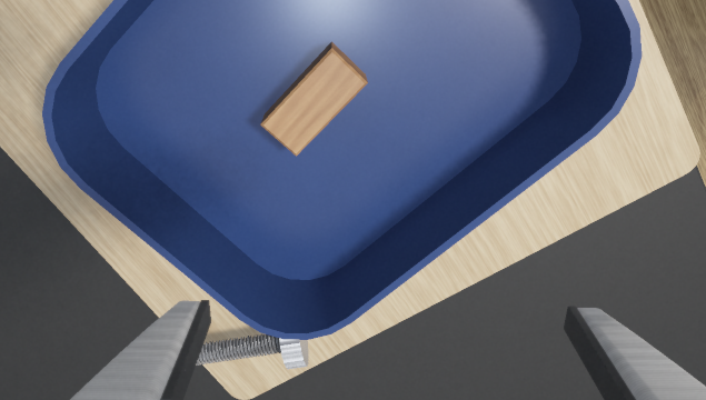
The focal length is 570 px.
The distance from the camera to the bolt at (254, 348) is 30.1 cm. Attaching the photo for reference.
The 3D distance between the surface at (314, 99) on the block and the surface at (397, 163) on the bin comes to 5.8 cm.
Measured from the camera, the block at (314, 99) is 24.4 cm away.
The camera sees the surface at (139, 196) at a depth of 25.3 cm.
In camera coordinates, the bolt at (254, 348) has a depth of 30.1 cm.
